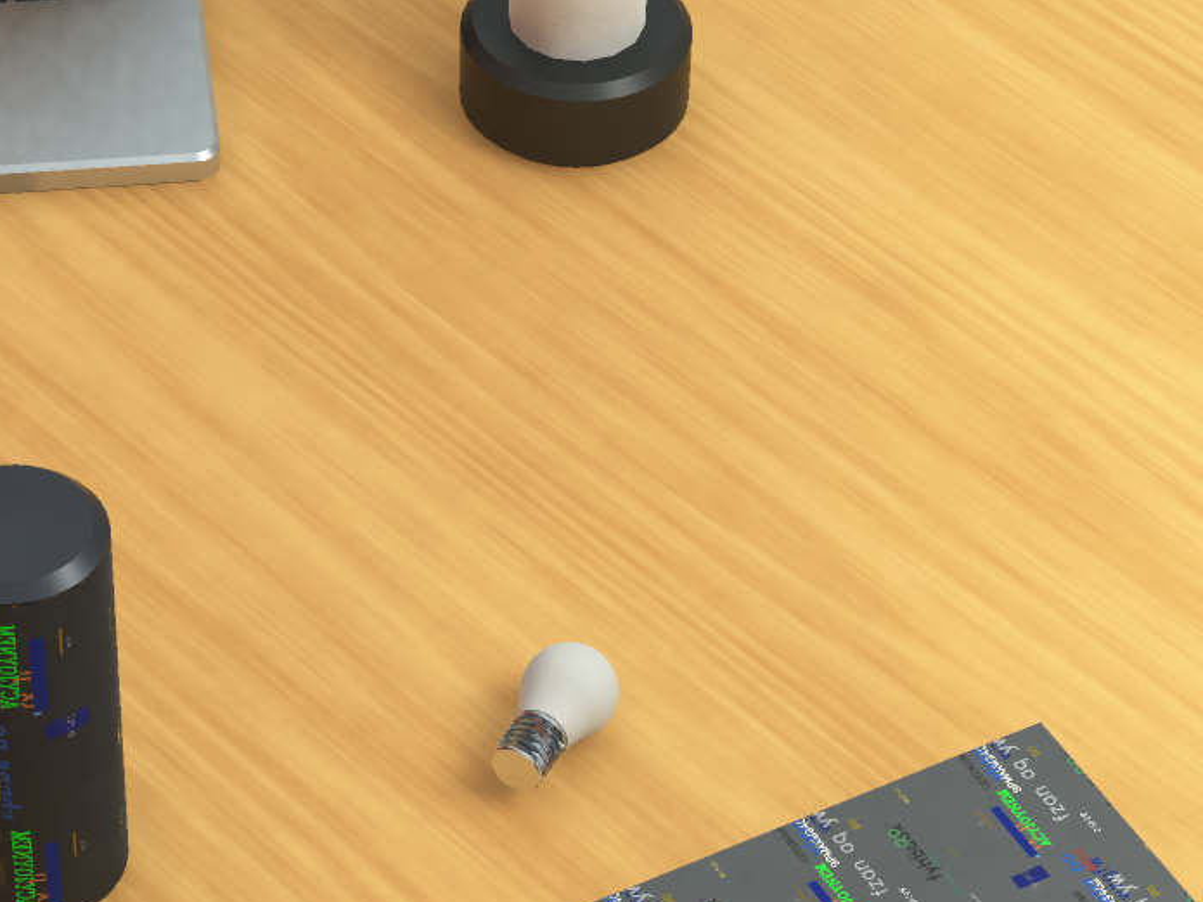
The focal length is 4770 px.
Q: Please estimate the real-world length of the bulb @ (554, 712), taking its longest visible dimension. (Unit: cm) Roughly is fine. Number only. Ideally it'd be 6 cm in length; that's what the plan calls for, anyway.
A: 5
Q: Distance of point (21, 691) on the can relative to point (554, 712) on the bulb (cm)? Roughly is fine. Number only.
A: 18
